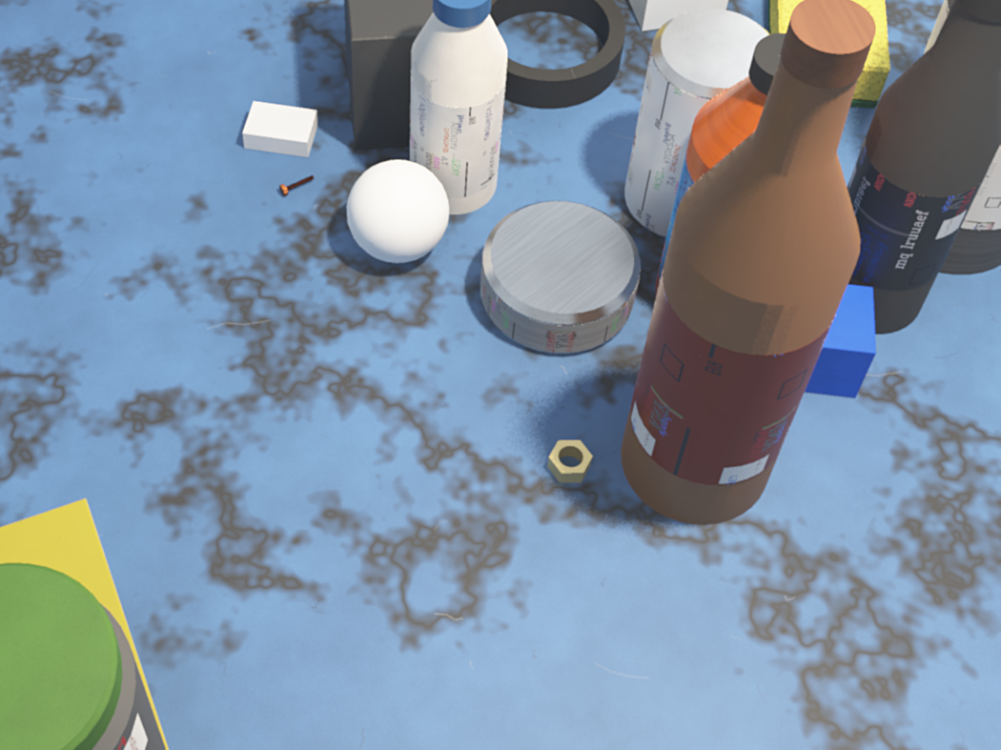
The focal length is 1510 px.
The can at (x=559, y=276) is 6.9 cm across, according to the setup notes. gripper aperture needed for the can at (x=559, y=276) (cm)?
6.9 cm

